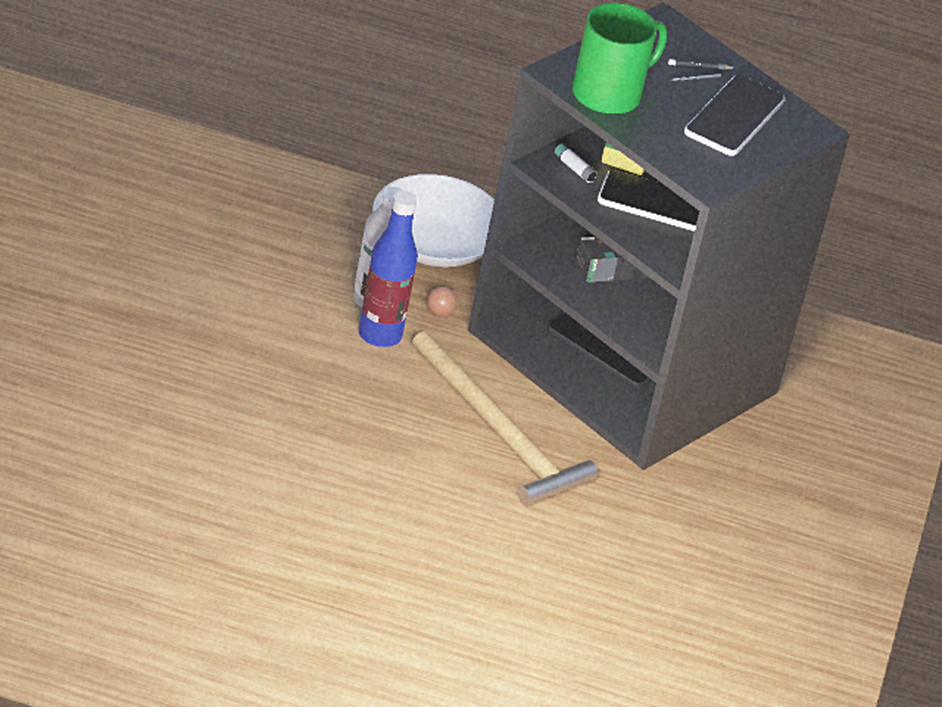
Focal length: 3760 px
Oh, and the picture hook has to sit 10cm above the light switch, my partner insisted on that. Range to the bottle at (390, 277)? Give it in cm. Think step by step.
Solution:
Physical size ≈ 6.0 cm
Edge pixels: (369, 264), (414, 272)
Size in pixels = √((414 - 369)² + (272 - 264)²) = 46 px
Depth = focal length · physical size / size in pixels = 3760 · 6.0 / 46 = 490.4 cm
